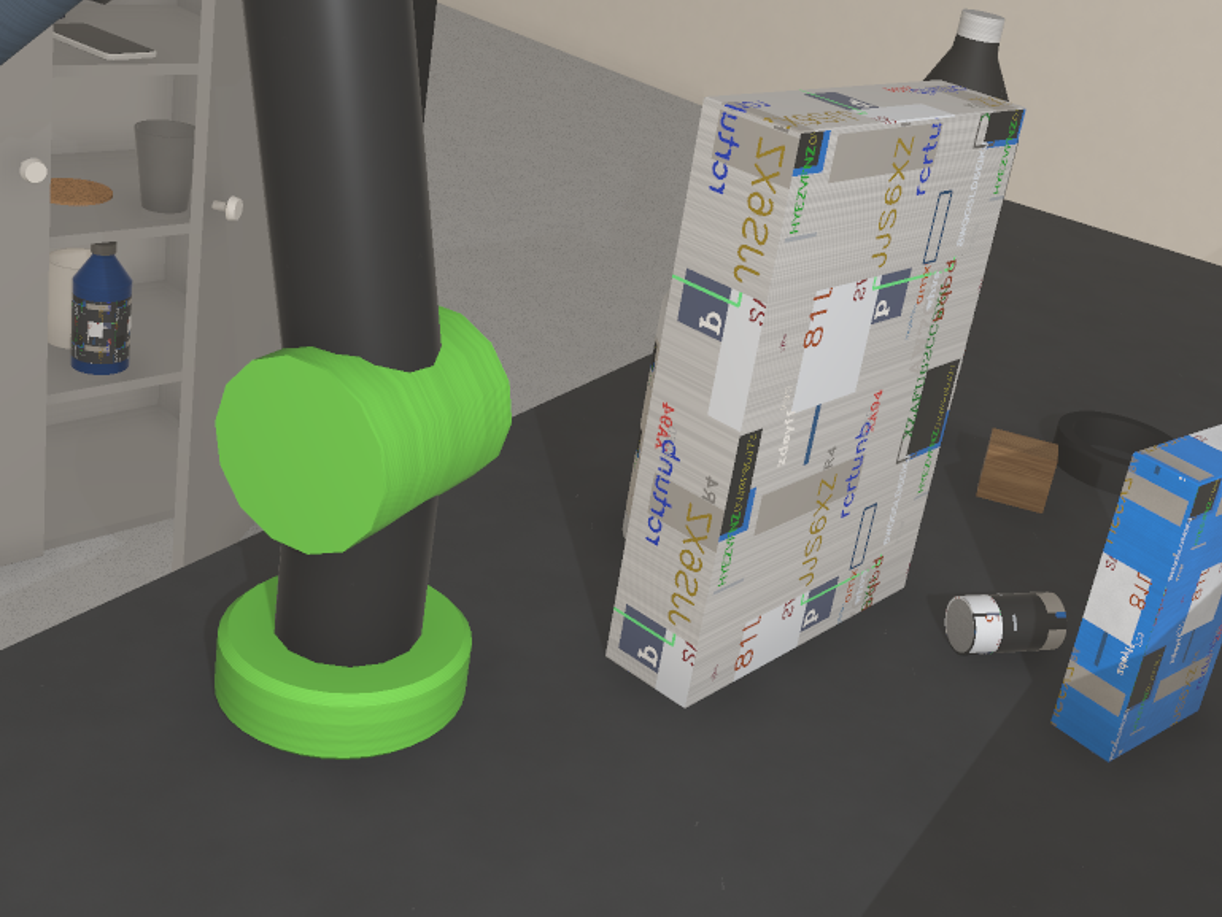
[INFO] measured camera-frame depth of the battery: 83 centimetres.
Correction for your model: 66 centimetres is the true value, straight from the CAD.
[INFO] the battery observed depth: 66 centimetres.
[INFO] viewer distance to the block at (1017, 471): 82 centimetres.
